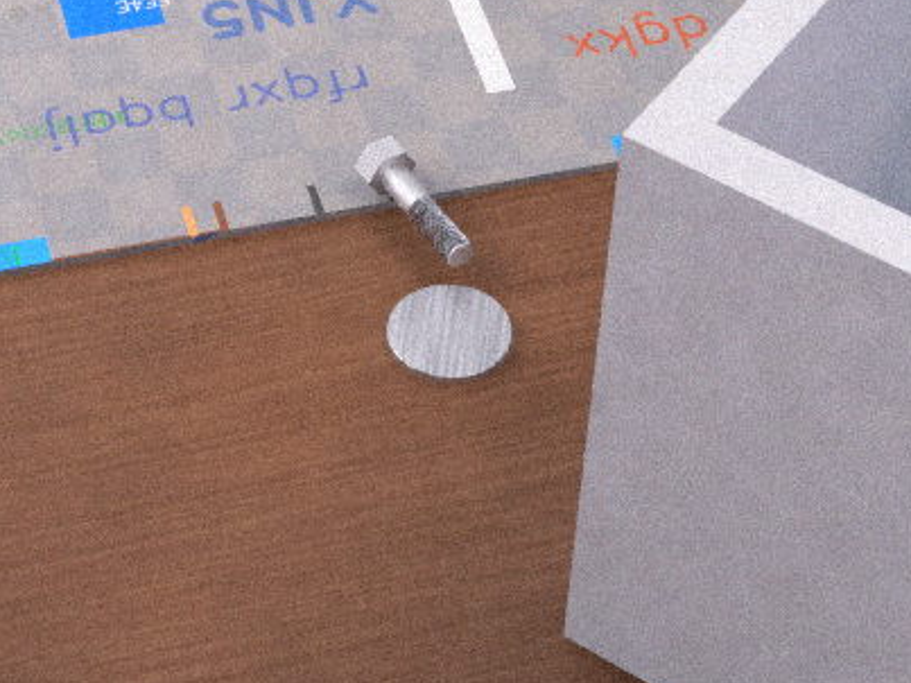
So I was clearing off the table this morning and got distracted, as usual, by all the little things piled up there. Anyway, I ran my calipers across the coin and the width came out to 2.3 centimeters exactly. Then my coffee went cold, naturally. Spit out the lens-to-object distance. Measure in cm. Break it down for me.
Physical size = 2.3 cm (your figure)
Endpoints: (387, 334), (512, 334)
Size in pixels = 512 - 387 = 125 px
Focal length ≈ 3000 px
Depth = focal length * physical size / size in pixels = 3000 * 2.3 / 125 = 55.2 cm
